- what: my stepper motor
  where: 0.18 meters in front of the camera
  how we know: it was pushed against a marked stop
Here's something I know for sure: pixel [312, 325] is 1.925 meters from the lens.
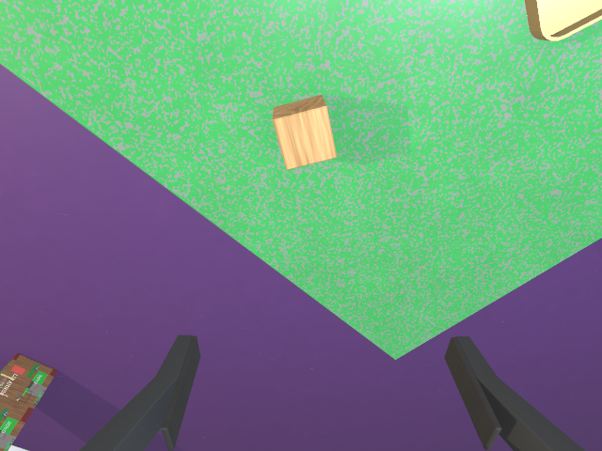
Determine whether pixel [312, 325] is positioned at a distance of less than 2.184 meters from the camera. Yes
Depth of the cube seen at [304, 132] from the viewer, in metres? Around 0.437 meters
